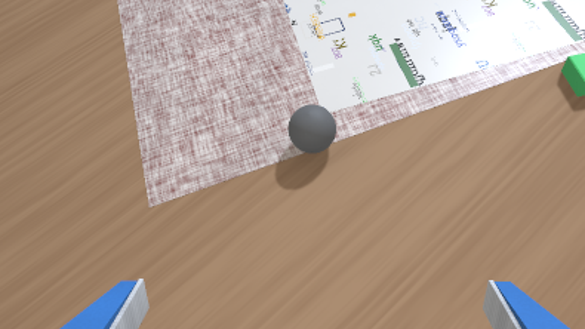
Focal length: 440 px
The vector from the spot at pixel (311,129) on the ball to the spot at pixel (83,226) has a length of 197 mm.
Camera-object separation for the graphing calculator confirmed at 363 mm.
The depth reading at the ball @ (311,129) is 329 mm.
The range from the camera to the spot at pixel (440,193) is 318 mm.
